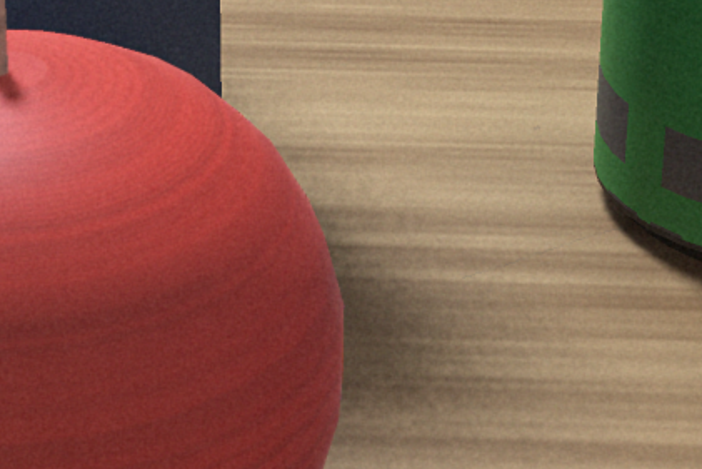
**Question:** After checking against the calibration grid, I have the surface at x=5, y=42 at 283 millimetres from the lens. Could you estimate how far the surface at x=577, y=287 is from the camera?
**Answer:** 388 millimetres

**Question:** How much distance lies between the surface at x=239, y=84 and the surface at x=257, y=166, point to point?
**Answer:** 160 millimetres

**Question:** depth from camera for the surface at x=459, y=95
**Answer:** 445 millimetres

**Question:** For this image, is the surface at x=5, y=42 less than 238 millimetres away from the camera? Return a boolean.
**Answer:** False

